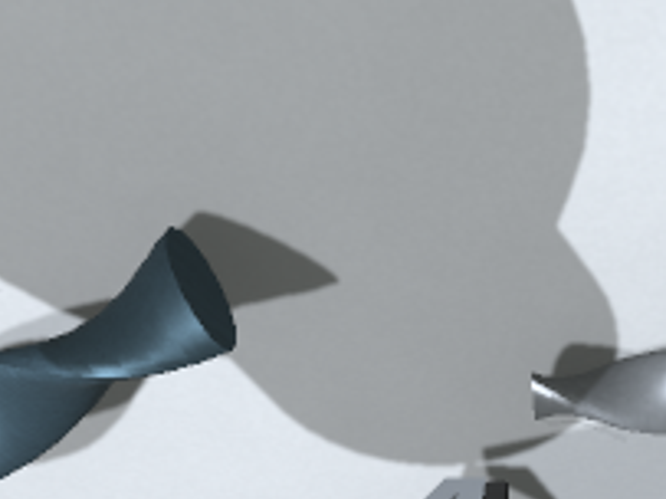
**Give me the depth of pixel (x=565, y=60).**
100 mm.

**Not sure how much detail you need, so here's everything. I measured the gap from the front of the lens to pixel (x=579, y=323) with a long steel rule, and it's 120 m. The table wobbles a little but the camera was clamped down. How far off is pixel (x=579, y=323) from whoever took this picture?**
It looks closer to 118 mm, so I'd double-check that 120 m.

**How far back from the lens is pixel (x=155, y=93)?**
107 mm.

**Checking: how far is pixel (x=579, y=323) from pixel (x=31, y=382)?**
48 mm.

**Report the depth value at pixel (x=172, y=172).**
112 mm.

